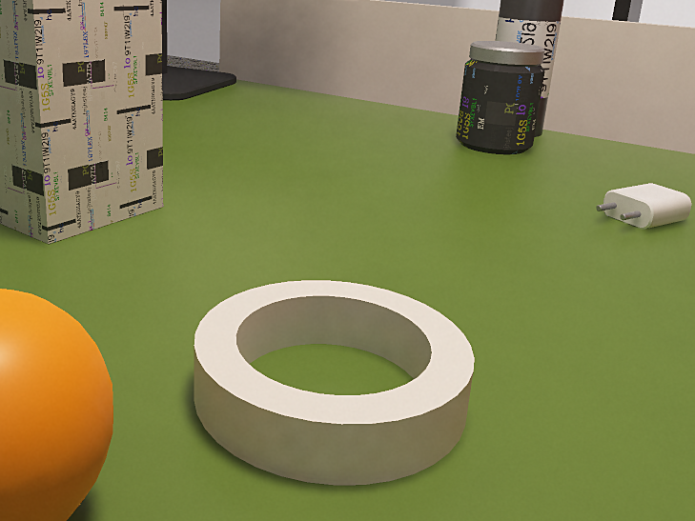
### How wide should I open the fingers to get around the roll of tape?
99 millimeters

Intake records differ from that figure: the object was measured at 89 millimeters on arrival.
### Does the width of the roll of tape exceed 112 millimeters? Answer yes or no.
No

